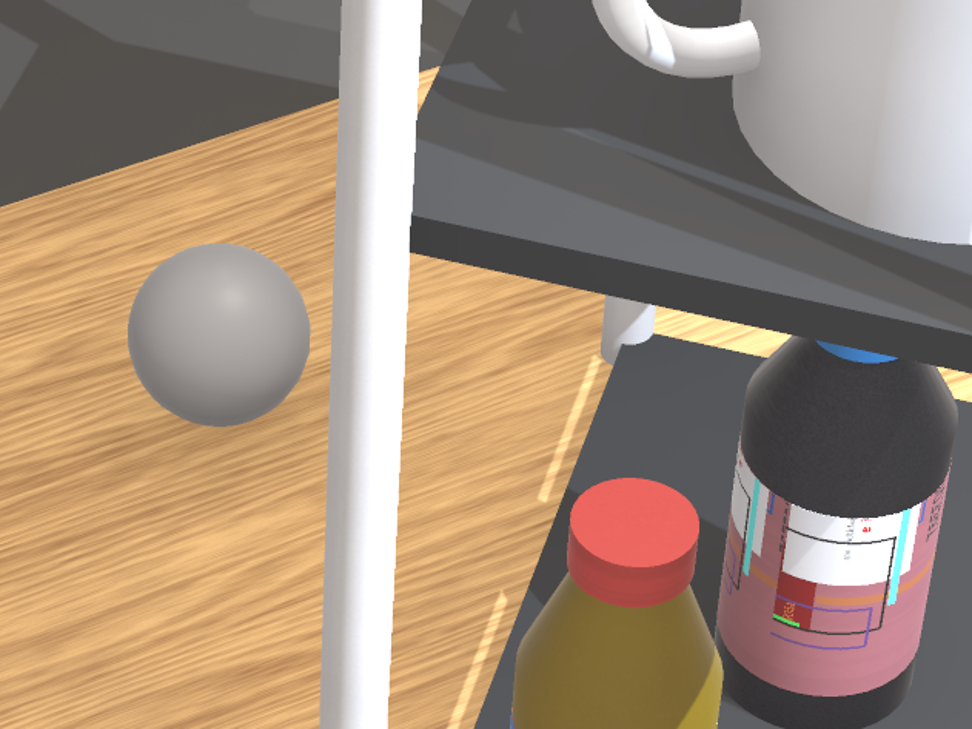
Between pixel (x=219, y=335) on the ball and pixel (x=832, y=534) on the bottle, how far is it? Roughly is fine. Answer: about 21 centimeters
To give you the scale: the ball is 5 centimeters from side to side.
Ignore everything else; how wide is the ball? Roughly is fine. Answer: 5 centimeters
